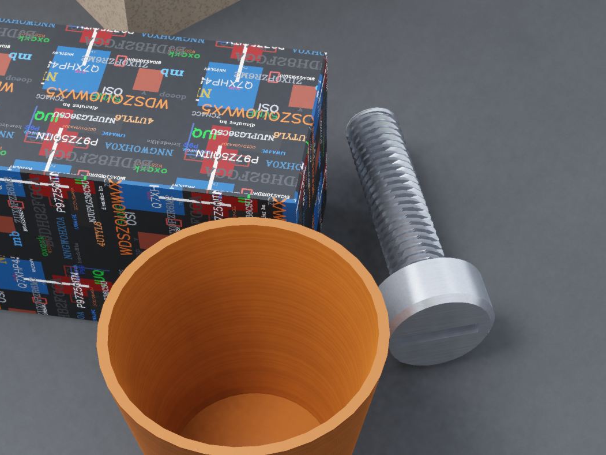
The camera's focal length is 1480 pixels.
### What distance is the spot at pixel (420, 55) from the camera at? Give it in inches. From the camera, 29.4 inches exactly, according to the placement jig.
29.4 inches.

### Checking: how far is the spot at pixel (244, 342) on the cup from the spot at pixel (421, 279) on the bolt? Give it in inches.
3 inches.

